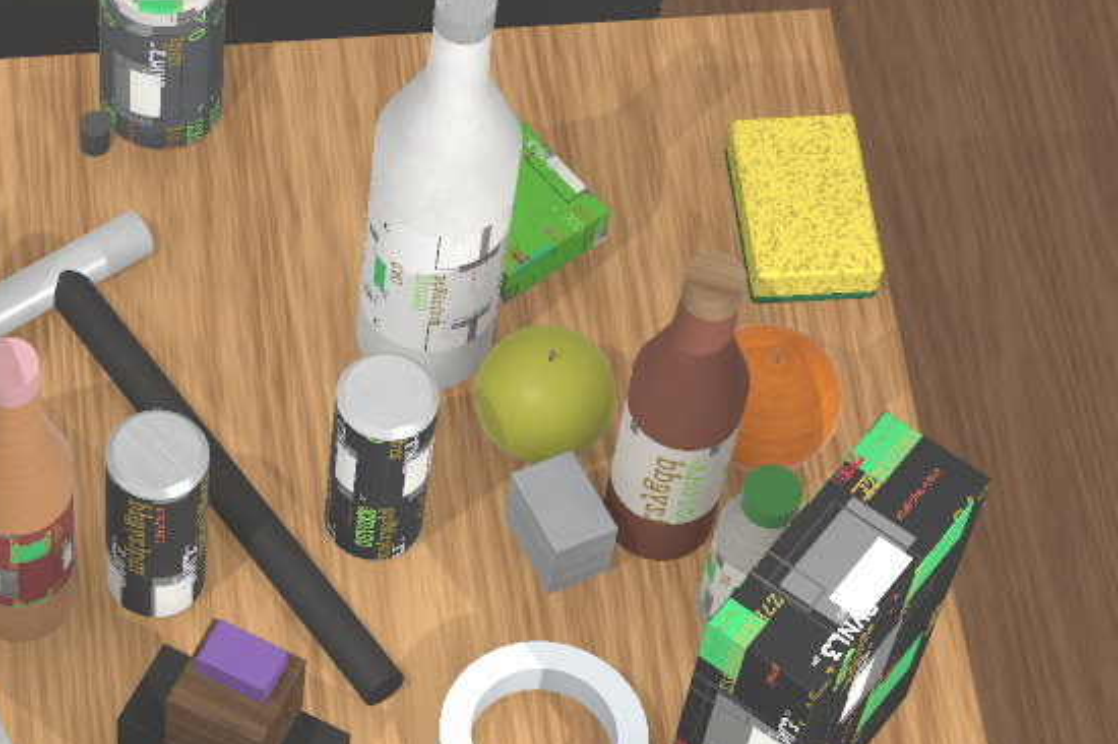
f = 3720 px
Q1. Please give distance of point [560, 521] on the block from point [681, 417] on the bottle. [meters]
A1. 0.11 metres

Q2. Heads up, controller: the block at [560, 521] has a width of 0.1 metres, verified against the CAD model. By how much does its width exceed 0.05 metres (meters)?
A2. 0.05 metres

